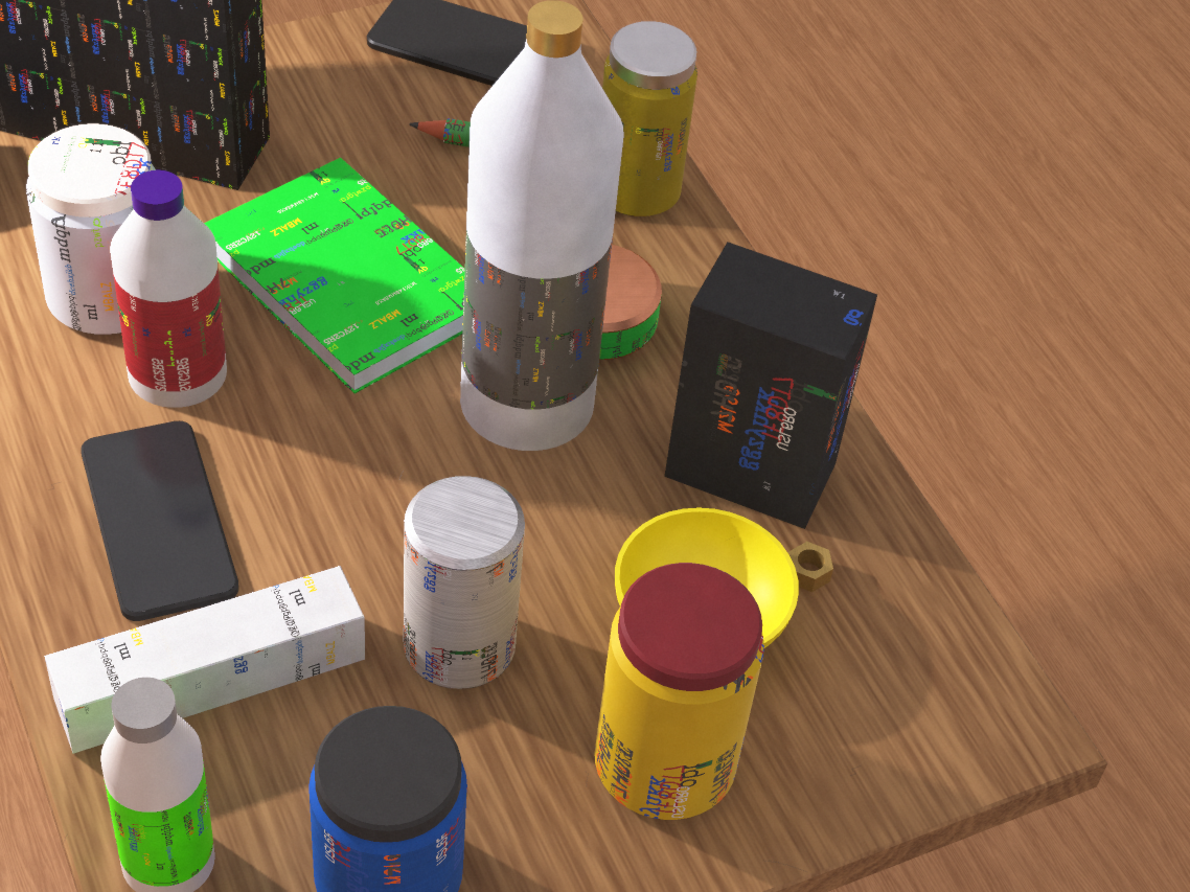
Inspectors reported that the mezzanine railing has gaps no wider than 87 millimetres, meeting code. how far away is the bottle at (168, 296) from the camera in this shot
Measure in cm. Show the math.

Real size ≈ 6.2 cm
Edges: (116, 295), (218, 282)
Size in pixels = √((218 - 116)² + (295 - 282)²) = 103 px
Focal length ≈ 2070 px
Depth = focal length × real size / size in pixels = 2070 × 6.2 / 103 = 124.6 cm
